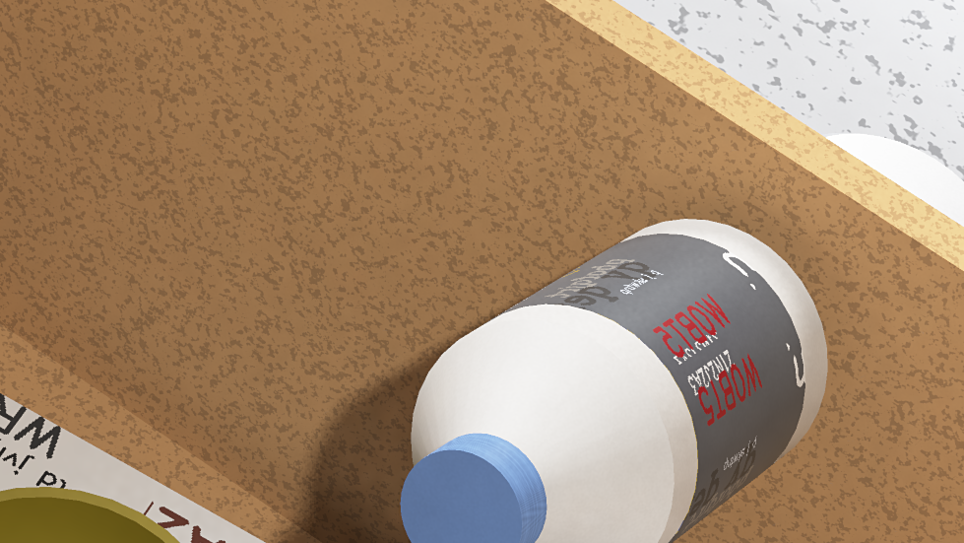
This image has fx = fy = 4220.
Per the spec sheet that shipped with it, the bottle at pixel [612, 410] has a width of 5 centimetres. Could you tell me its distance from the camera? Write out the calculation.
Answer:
Physical size = 5.0 cm (from the question)
Edge pixels: (534, 295), (682, 534)
Size in pixels = sqrt((682 - 534)^2 + (534 - 295)^2) = 281 px
Depth = focal length * physical size / size in pixels = 4220 * 5.0 / 281 = 75.1 cm
